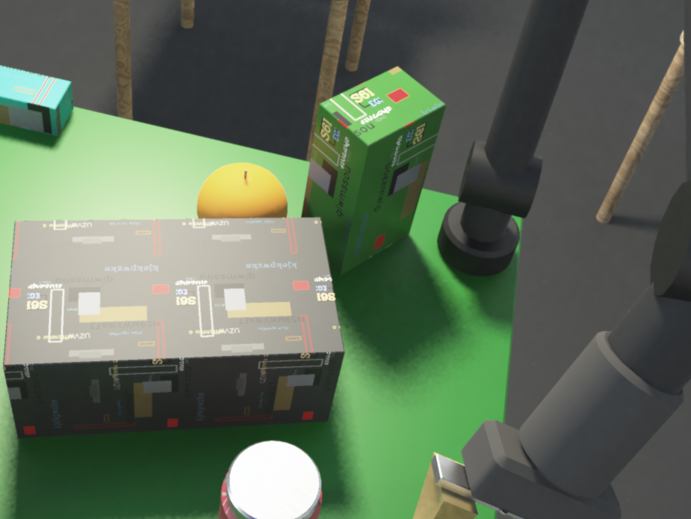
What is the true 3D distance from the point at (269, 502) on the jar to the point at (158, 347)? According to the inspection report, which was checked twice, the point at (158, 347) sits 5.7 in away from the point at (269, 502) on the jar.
5.7 in
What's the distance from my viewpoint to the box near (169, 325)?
about 29.1 in
